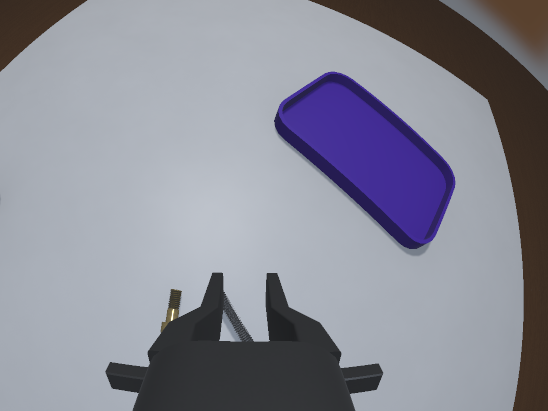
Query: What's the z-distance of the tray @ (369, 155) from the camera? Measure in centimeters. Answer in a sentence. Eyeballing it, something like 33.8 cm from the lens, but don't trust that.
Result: The distance between the lens and the tray @ (369, 155) is 28.1 cm.
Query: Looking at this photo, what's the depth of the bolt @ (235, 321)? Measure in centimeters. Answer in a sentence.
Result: Along the camera's viewing axis, the bolt @ (235, 321) is 17.7 cm out.
